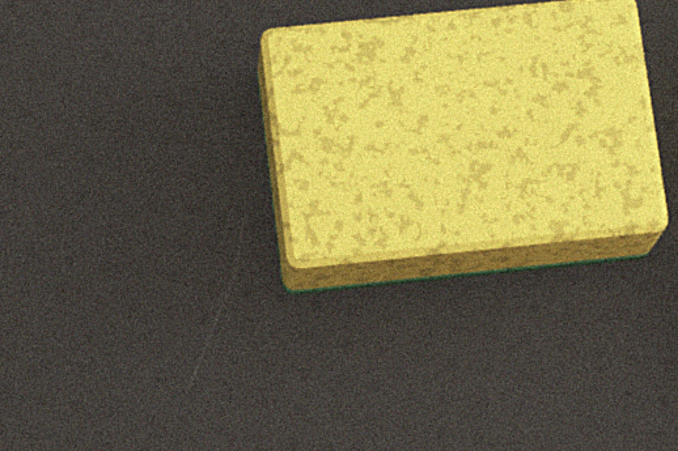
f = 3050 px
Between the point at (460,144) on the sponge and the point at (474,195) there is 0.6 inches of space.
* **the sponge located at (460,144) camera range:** 33.6 inches.
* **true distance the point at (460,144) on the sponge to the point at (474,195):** 0.6 inches.
